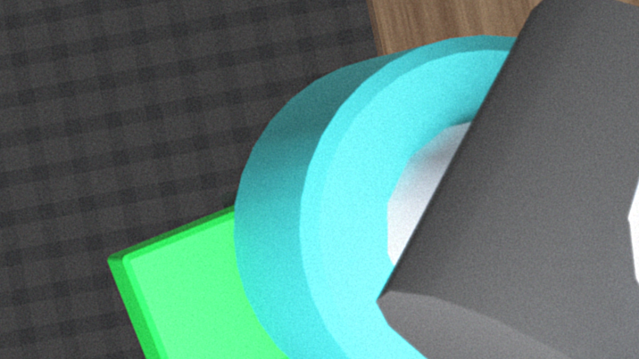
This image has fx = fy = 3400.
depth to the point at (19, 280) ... 178 cm.
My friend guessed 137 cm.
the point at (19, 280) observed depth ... 178 cm.
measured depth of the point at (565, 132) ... 54 cm.
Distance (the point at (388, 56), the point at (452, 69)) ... 3 cm.
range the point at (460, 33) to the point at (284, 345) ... 37 cm.
